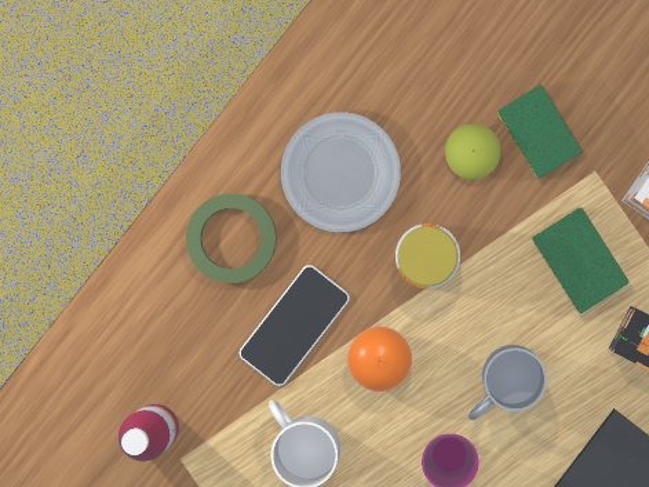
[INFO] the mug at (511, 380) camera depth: 3.24 m.
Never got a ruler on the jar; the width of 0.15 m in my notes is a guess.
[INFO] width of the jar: 0.08 m.
